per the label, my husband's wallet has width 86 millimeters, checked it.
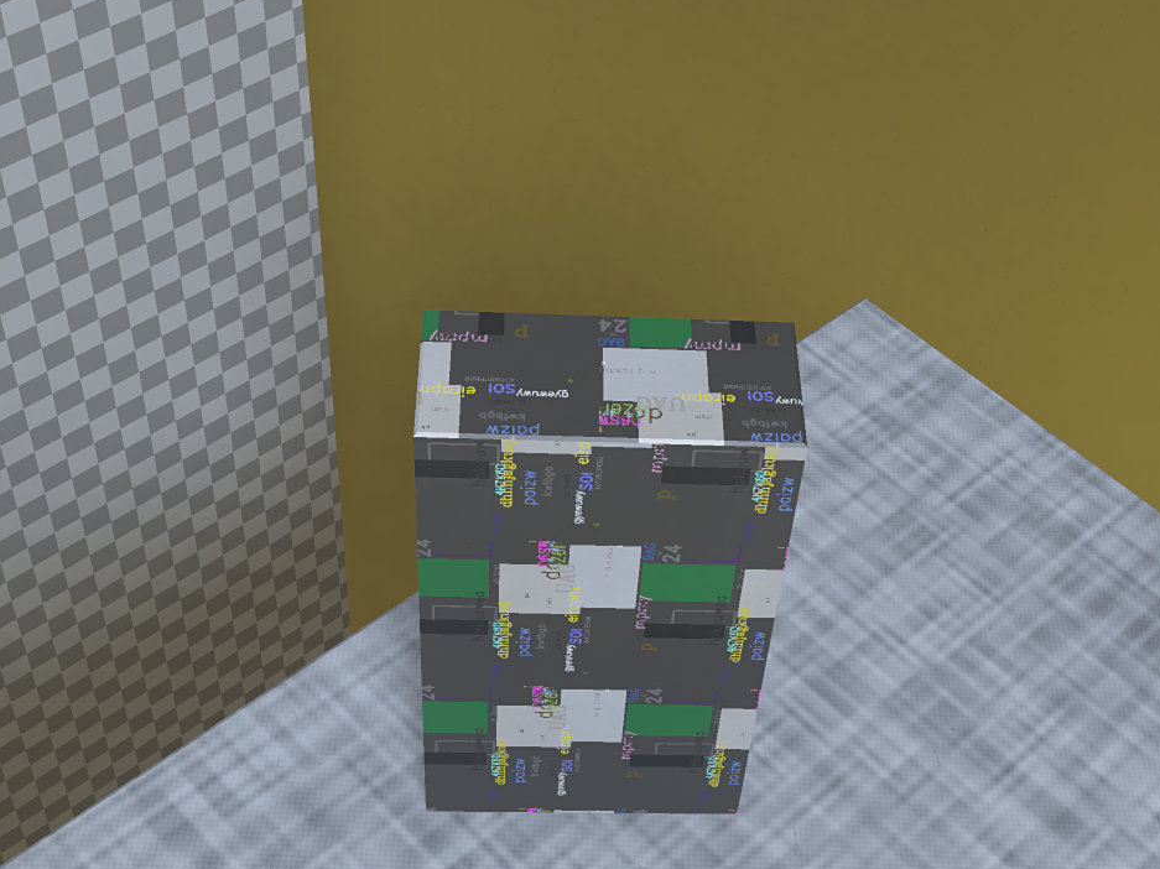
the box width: 88 millimeters
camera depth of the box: 466 millimeters
